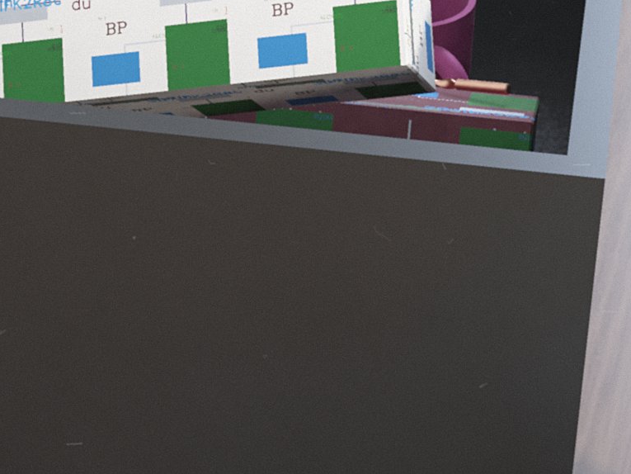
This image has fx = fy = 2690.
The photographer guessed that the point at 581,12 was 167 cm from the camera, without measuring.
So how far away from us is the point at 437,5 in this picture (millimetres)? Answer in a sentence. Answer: The distance between the lens and the point at 437,5 is 1212 mm.
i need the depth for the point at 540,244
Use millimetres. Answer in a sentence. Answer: Measured from the camera, the point at 540,244 is 874 mm away.
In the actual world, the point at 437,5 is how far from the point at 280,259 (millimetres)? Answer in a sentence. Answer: The vector from the point at 437,5 to the point at 280,259 has a length of 347 mm.
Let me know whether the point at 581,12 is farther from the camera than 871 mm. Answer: yes
